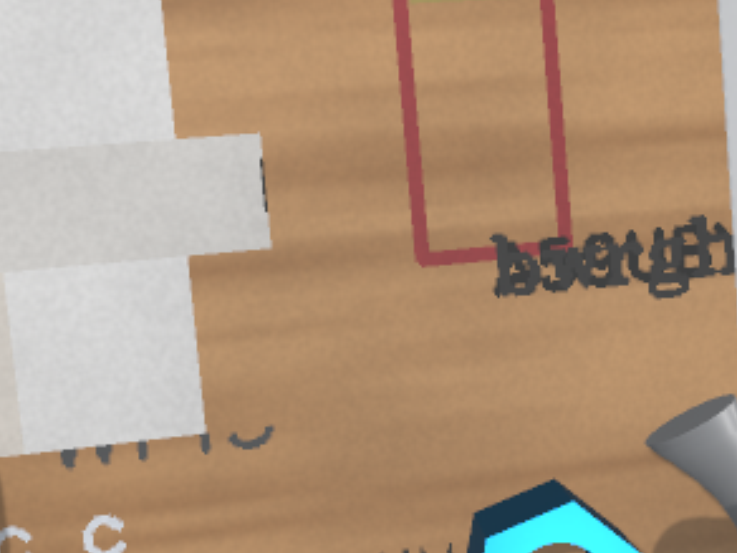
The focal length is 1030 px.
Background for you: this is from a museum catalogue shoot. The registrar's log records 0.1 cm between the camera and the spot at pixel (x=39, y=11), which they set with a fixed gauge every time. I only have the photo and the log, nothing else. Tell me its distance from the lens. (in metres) It looks closer to 0.102 m, so I'd double-check that 0.1 cm.
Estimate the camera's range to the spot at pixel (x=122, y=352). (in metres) Somewhere near 0.105 m.
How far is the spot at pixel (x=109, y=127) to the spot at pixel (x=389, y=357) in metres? They're about 0.036 m apart.
